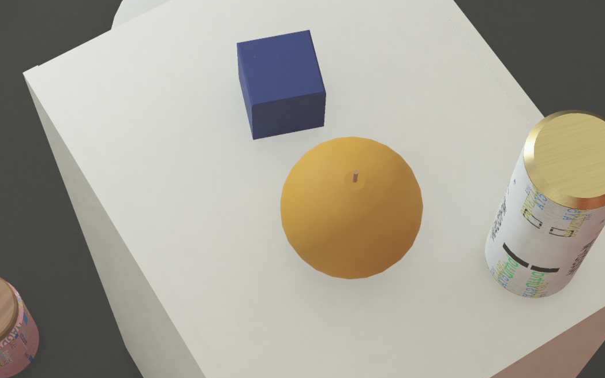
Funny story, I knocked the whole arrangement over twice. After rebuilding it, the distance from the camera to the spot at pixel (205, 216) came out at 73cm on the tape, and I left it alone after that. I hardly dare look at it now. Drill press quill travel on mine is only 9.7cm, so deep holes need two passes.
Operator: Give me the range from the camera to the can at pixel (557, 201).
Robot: 59.4cm
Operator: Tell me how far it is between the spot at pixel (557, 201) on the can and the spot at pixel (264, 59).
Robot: 20.8cm
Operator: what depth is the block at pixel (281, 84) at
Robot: 71.7cm
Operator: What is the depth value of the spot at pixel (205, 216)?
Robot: 73cm
